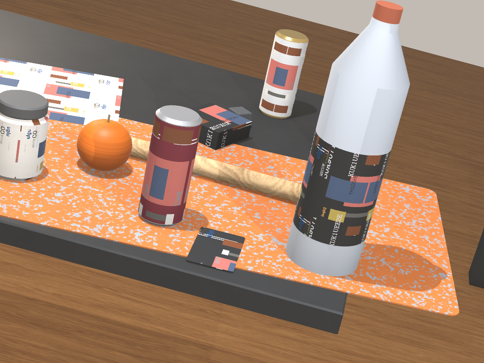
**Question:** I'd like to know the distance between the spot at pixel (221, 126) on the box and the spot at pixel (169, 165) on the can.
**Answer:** 291 mm.

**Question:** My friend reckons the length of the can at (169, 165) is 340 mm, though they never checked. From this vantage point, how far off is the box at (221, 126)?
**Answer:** 1360 mm.

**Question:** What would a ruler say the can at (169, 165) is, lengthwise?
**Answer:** 141 mm.

